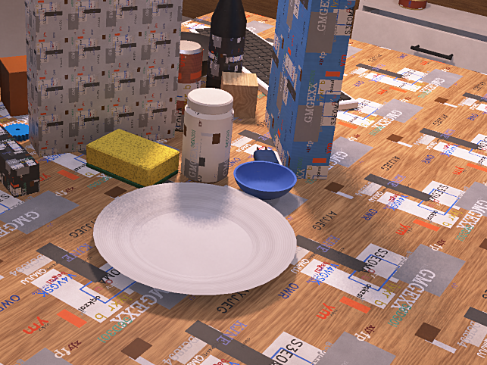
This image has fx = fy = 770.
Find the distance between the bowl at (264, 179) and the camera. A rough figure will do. 106 cm
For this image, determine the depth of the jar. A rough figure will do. 101 cm
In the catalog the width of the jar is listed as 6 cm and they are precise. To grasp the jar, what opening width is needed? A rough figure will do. 6 cm
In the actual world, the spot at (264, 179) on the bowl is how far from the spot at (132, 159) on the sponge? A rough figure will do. 17 cm
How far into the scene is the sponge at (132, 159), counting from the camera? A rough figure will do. 95 cm
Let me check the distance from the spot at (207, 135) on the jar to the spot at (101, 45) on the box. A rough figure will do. 18 cm
